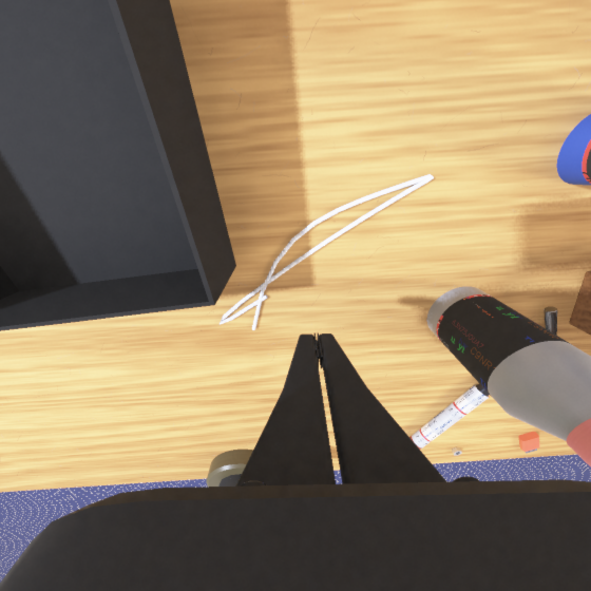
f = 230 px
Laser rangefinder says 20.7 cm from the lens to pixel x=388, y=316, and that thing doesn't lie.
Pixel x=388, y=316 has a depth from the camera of 20.7 cm.
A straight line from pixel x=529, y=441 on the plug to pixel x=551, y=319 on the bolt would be 19.9 cm long.
